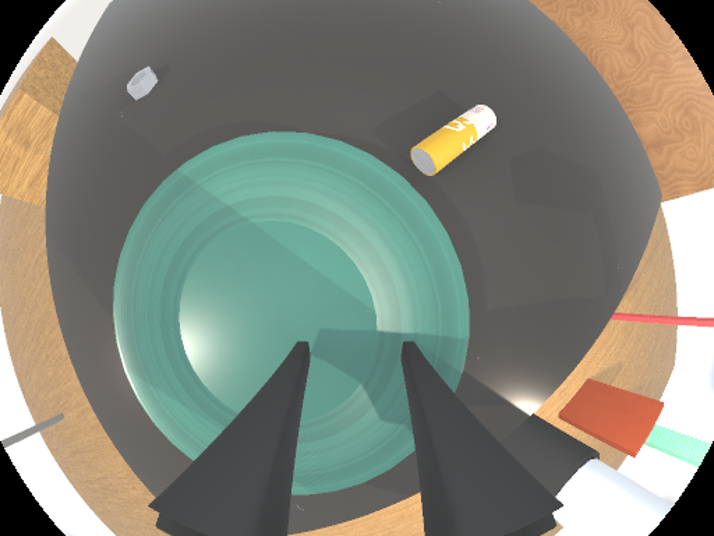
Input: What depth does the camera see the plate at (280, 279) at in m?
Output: 0.113 meters.
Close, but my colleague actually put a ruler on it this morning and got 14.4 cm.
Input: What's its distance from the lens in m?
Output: 0.144 meters.
